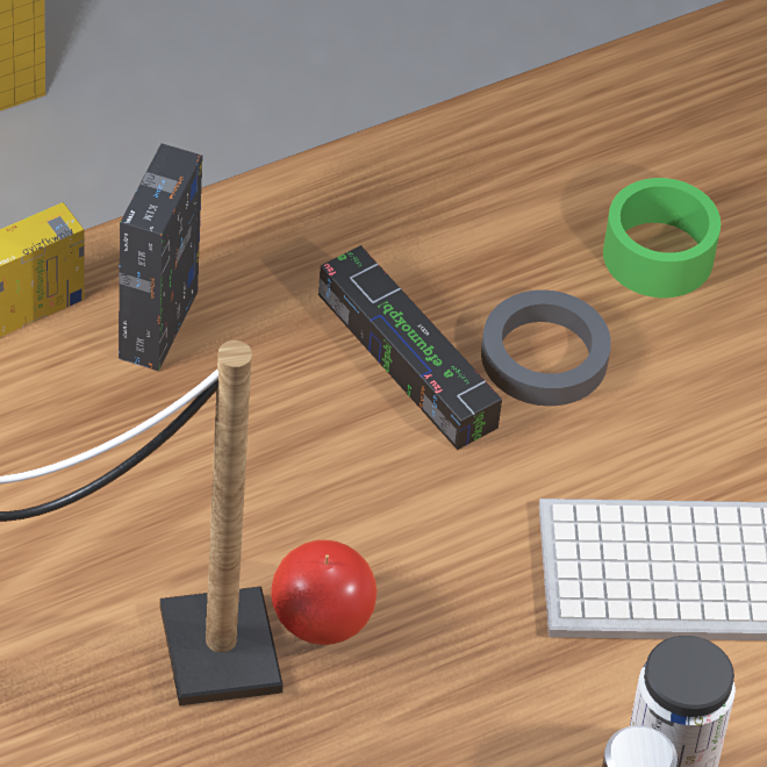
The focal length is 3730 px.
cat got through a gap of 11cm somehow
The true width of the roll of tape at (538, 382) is 11cm.
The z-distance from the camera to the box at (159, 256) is 303cm.
